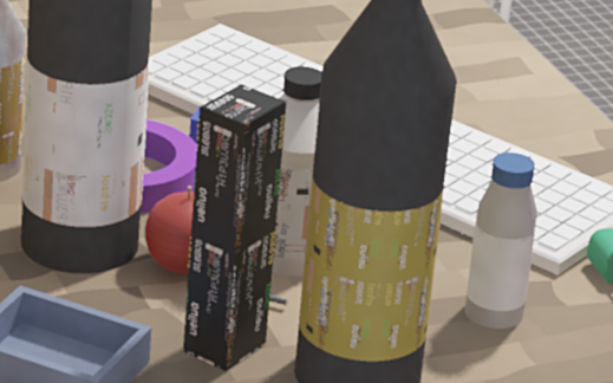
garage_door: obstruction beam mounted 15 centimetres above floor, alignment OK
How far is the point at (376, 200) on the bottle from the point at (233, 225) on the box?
11 centimetres.
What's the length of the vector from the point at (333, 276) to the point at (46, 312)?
22 centimetres.
